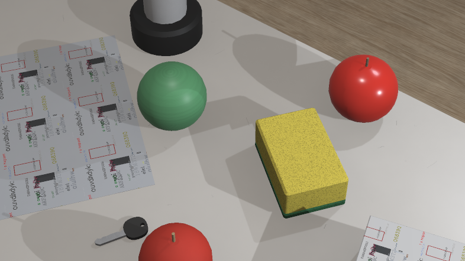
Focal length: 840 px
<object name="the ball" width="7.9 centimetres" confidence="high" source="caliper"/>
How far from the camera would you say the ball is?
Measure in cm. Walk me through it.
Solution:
True size ≈ 7.9 cm (from the question)
Endpoints: (137, 96), (206, 96)
Size in the image = 206 - 137 = 69 px
Distance = focal length * true size / size in the image = 840 * 7.9 / 69 = 96.2 cm
